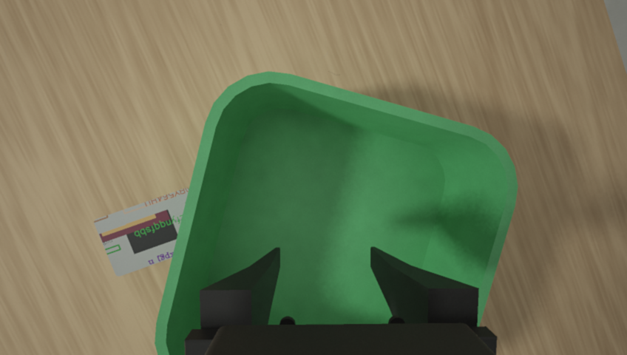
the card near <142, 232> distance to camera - 219 mm.
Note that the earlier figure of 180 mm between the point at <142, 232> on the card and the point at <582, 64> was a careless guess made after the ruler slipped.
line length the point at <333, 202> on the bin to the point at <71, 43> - 257 mm.
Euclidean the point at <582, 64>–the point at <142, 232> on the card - 427 mm.
